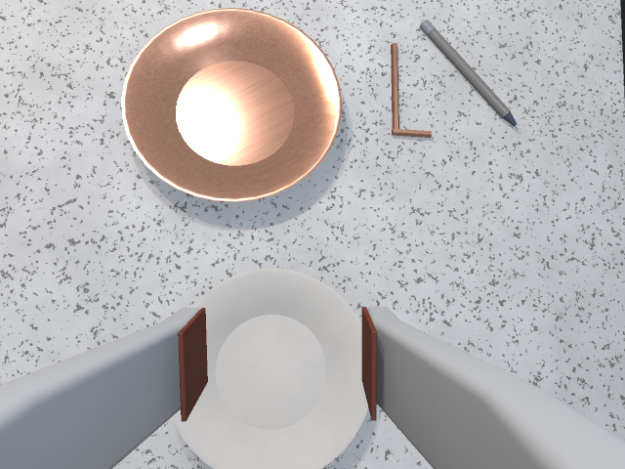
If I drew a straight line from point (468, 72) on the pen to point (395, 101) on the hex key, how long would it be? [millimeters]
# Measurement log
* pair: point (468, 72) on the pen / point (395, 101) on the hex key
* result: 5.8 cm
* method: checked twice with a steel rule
58 mm
